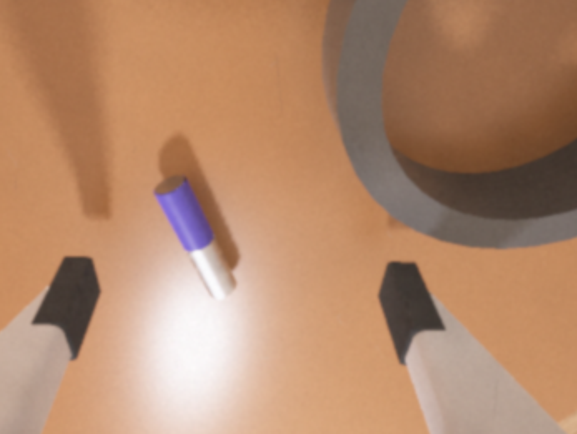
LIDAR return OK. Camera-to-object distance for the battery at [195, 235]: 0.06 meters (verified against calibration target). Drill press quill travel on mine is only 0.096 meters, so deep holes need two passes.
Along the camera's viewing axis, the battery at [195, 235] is 0.06 meters out.
